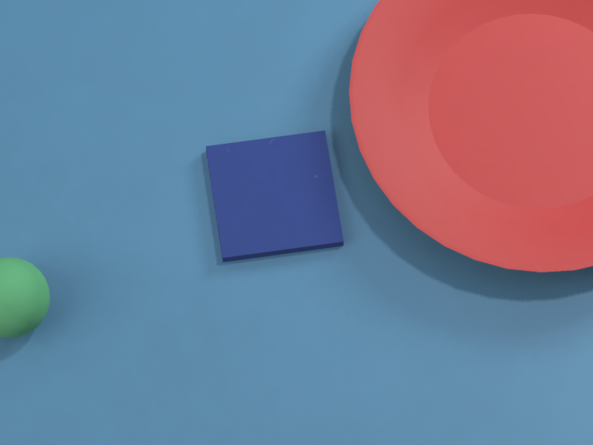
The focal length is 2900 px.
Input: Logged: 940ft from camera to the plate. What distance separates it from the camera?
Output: That 940ft doesn't fit this picture. I'd estimate 5ft.
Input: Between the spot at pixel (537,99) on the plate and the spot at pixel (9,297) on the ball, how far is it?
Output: about 1ft
